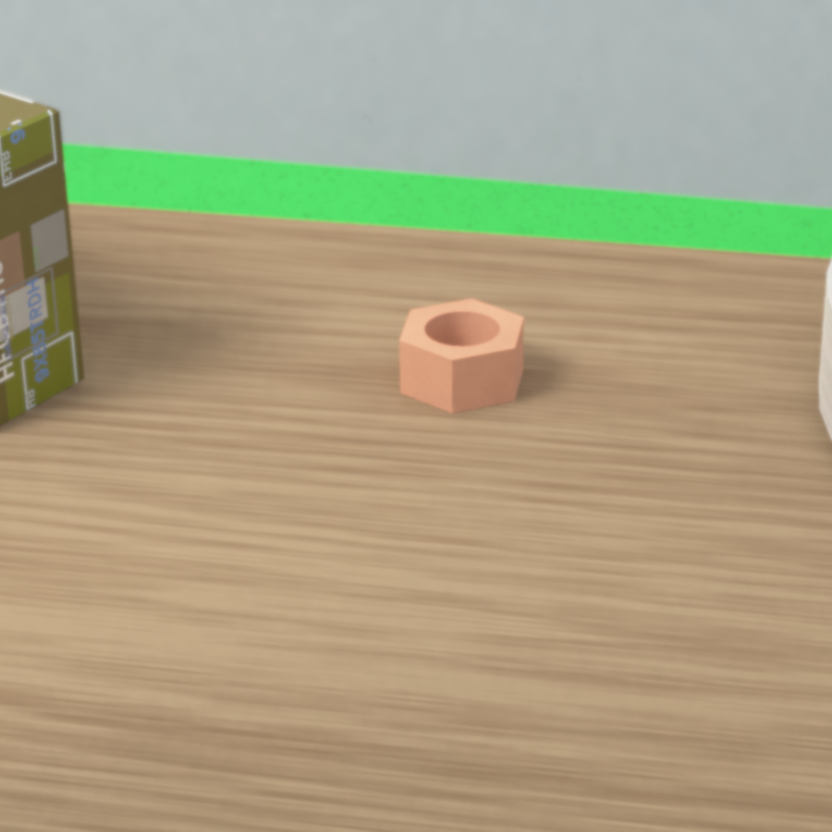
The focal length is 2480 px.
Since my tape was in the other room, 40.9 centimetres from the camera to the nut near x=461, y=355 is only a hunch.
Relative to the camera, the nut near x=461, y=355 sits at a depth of 54 centimetres.
